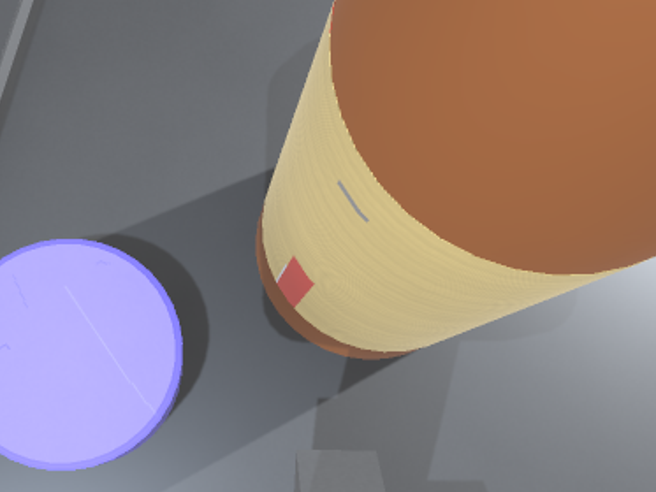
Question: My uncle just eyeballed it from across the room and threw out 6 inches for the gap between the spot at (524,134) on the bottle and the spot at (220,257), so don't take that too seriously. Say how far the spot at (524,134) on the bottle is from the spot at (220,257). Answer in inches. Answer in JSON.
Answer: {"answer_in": 4}

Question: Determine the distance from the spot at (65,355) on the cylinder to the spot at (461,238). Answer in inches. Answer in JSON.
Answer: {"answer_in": 3}

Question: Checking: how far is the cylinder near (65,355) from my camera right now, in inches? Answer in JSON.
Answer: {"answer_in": 5}

